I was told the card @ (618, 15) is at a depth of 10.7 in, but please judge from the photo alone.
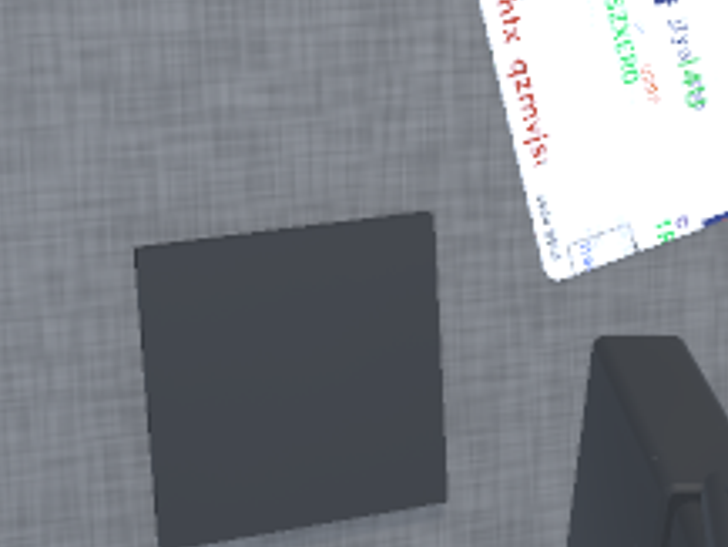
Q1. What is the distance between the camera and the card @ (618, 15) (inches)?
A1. 9.9 in

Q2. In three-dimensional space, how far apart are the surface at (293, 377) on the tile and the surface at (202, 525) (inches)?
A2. 1.2 in

